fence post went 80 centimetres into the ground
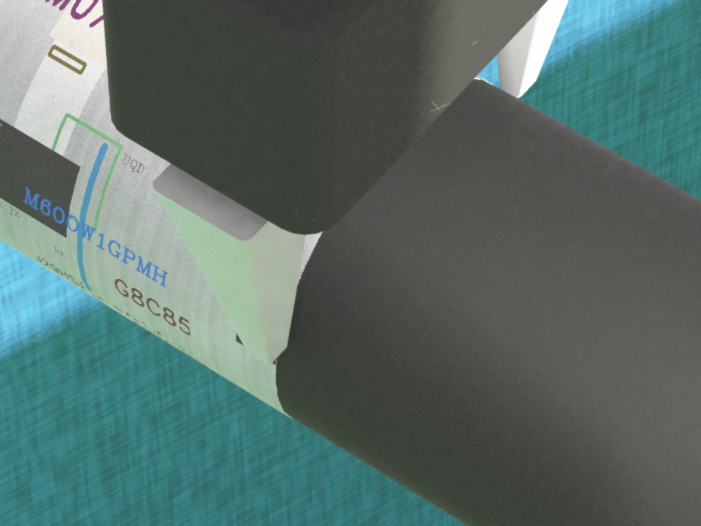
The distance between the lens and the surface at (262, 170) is 65.9 centimetres.
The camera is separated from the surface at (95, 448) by 142.9 centimetres.
